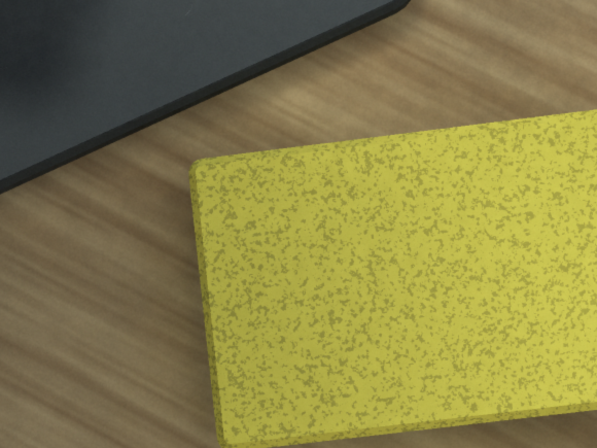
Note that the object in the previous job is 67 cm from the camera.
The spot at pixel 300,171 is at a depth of 33.9 cm.
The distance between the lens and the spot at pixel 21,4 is 36.6 cm.
